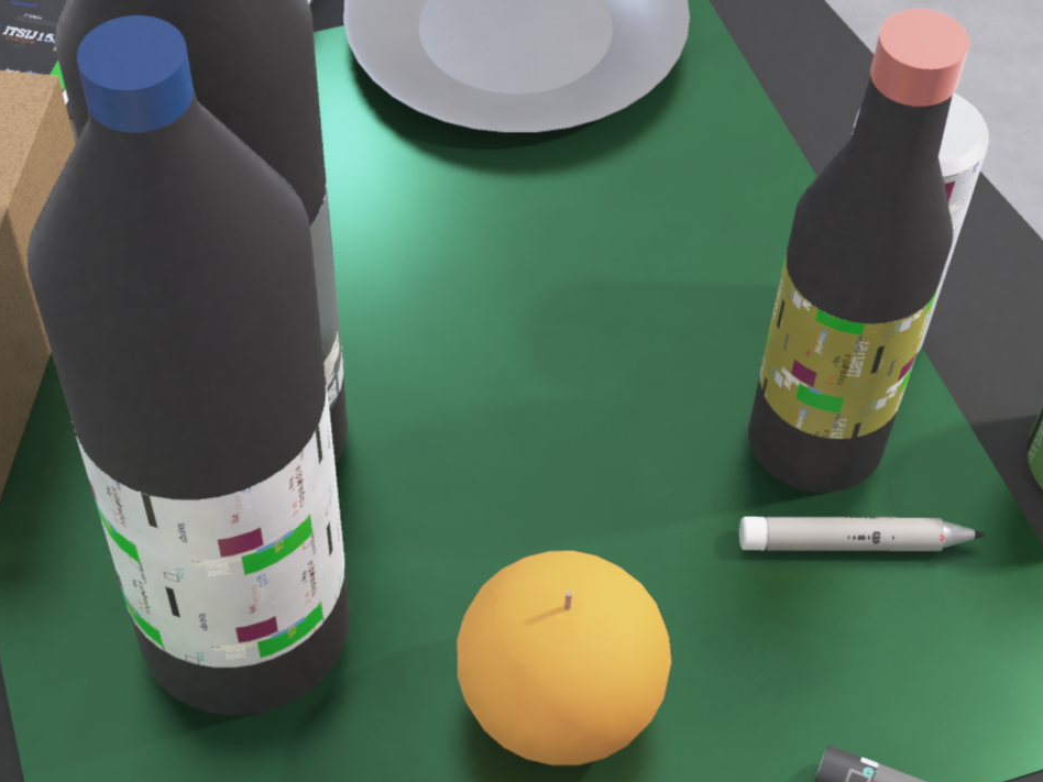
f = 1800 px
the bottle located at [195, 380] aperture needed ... 85 mm
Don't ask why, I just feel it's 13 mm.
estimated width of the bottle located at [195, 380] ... 85 mm
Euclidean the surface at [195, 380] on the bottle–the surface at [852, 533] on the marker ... 328 mm
